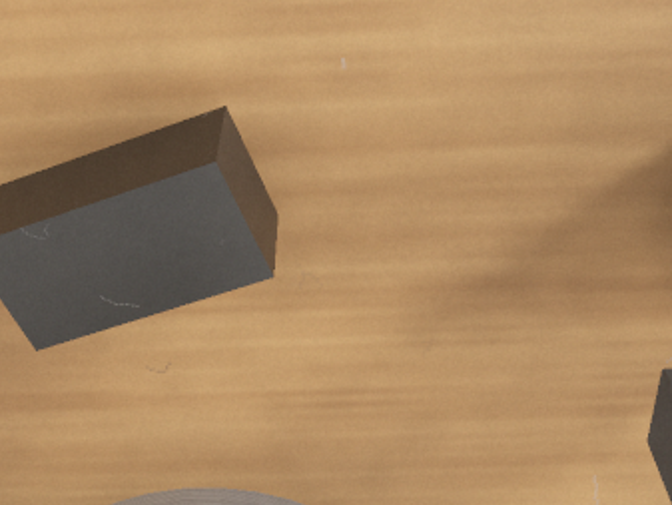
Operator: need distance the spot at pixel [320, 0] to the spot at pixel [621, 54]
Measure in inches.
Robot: around 2.2 inches
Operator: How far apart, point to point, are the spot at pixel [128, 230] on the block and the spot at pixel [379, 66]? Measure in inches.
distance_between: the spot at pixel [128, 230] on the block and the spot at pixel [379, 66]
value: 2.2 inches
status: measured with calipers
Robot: 2.2 inches
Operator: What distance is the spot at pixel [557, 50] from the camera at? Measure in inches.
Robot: around 7.3 inches
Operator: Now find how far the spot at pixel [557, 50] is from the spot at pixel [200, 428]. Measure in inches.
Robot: around 4.8 inches
